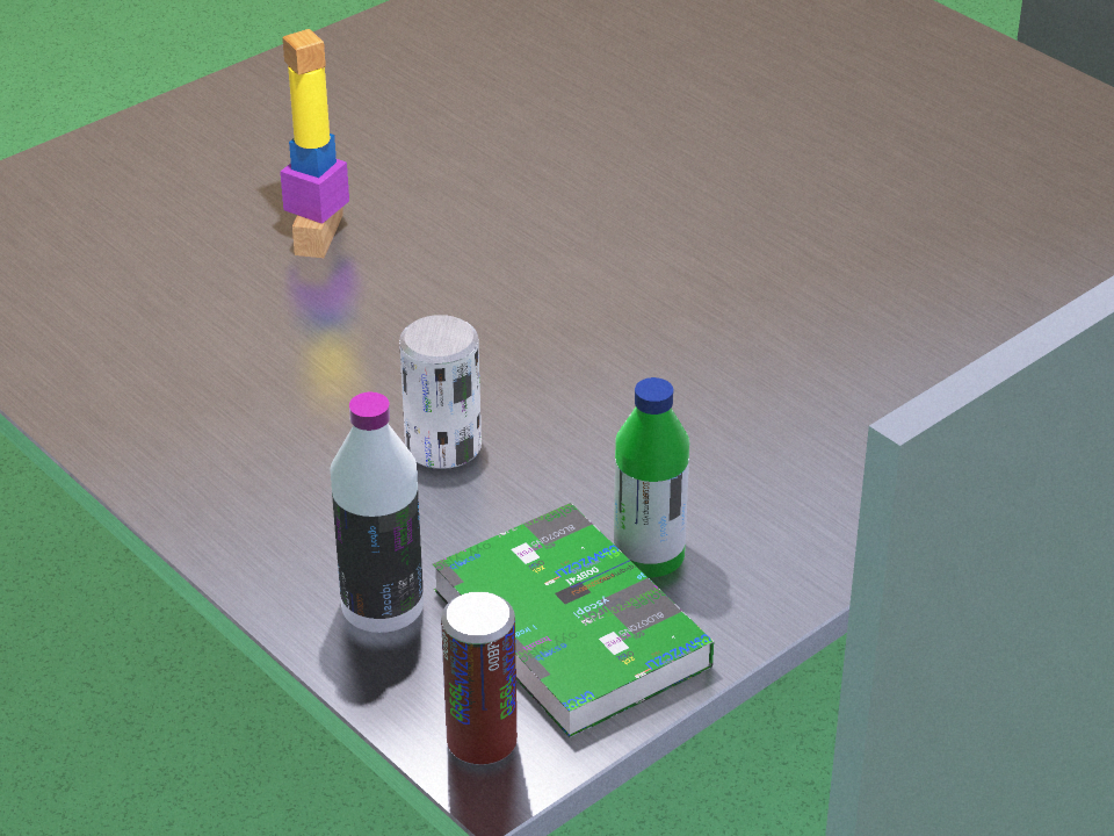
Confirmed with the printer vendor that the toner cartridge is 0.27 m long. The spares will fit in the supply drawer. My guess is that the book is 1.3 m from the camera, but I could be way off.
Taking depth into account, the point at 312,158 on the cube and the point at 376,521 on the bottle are 0.55 m apart.
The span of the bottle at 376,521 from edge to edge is 0.06 m.
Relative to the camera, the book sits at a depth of 1.81 m.
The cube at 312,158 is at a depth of 2.2 m.
